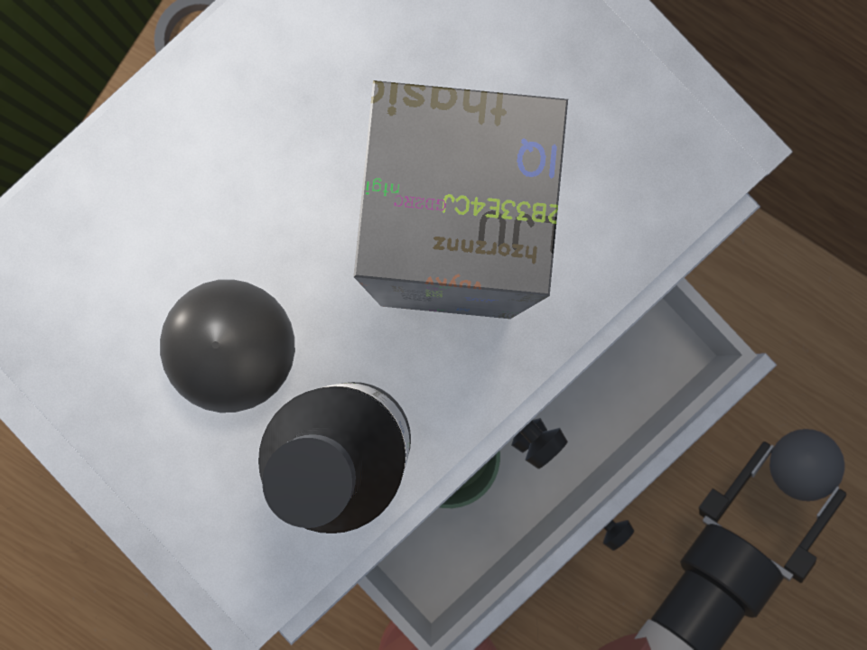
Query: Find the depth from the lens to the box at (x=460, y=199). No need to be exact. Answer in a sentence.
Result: The box at (x=460, y=199) sits about 0.42m away.
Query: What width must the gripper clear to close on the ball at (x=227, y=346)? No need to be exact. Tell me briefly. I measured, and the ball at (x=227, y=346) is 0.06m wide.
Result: 0.06m wide.
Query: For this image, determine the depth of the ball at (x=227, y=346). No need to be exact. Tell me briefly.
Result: 0.52m.
